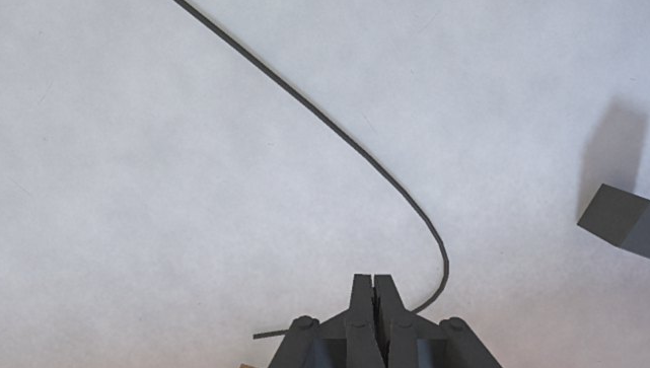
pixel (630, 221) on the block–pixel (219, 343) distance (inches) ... 15.9
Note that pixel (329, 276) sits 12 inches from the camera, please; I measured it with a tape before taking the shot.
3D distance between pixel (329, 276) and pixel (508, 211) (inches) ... 7
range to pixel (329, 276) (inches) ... 12
